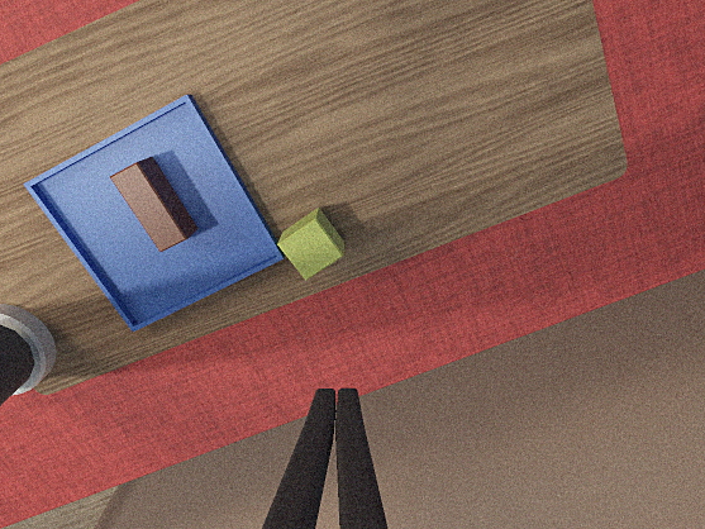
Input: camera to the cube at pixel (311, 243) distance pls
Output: 407 millimeters
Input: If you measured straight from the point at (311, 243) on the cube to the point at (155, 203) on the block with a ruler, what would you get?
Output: 130 millimeters
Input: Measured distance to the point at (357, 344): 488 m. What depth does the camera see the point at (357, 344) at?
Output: Roughly 488 millimeters. The 488 m figure must have the wrong number or unit.
